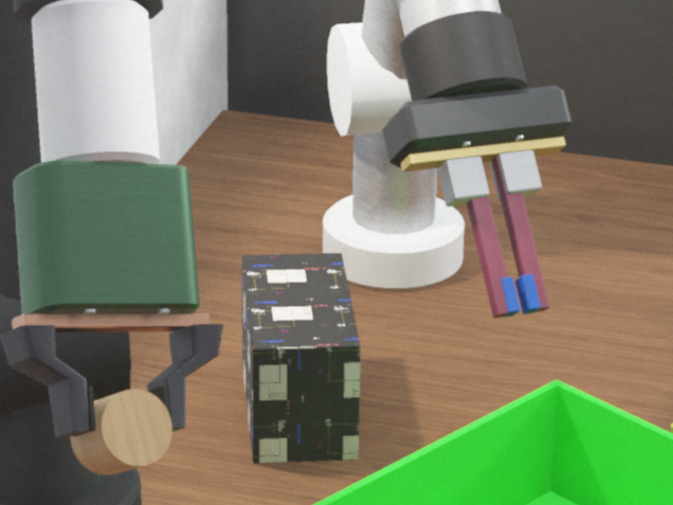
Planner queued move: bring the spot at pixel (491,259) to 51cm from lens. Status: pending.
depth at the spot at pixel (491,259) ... 134cm.
